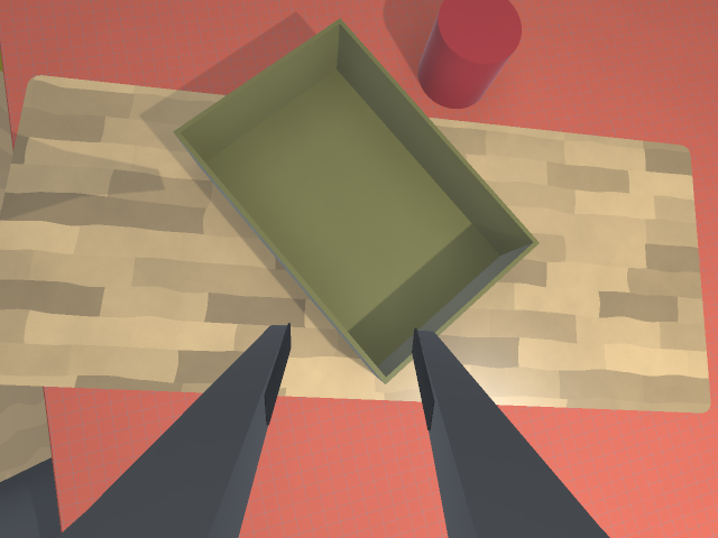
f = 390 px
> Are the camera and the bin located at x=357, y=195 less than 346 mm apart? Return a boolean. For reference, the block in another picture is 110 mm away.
True
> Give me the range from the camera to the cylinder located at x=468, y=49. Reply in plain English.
The cylinder located at x=468, y=49 has a depth from the camera of 264 mm.
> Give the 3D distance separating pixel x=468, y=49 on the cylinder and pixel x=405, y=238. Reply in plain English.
From pixel x=468, y=49 on the cylinder to pixel x=405, y=238 it is 135 mm.
